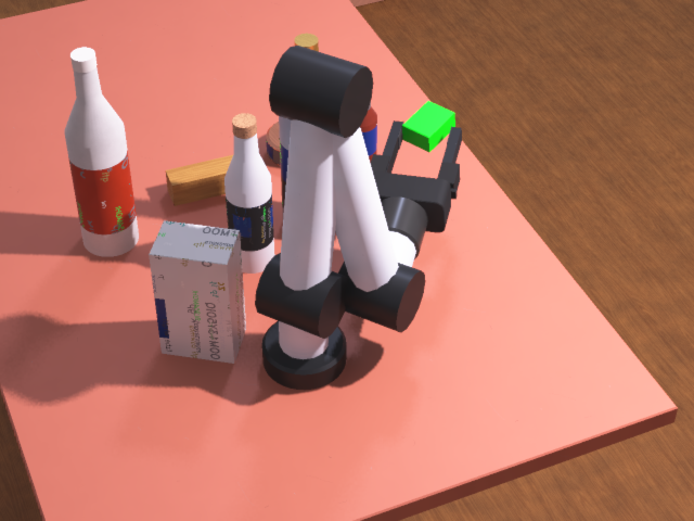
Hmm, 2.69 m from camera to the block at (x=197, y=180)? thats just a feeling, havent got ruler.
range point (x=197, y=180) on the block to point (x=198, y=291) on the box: 0.32 m
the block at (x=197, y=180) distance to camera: 1.9 m
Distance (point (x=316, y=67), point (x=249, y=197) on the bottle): 0.32 m
